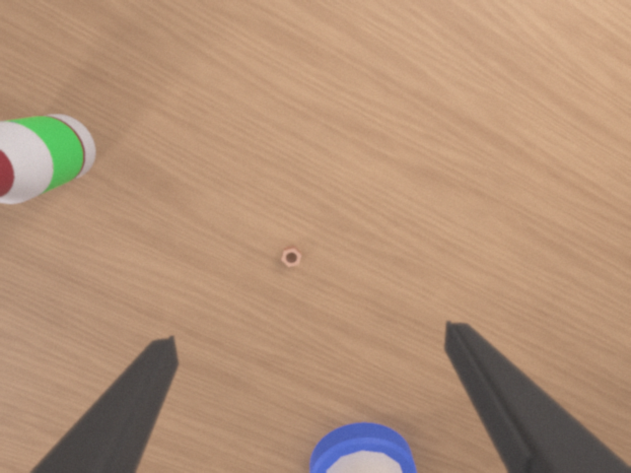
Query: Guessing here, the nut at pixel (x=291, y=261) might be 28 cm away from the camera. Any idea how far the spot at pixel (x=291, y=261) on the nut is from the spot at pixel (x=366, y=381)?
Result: approx. 12 cm
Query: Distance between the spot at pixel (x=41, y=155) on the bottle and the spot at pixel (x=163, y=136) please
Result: approx. 8 cm
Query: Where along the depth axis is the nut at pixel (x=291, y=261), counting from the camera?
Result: approx. 33 cm
